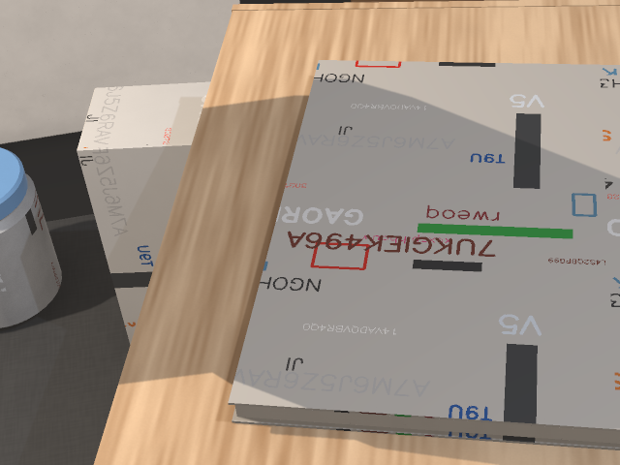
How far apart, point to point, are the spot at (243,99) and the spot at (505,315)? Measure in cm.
~18.6 cm

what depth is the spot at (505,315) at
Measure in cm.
~40.6 cm

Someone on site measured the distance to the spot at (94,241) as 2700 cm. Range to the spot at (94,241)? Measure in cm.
I think there's been a mix-up: it looks like 84.8 cm, not 2700 cm.

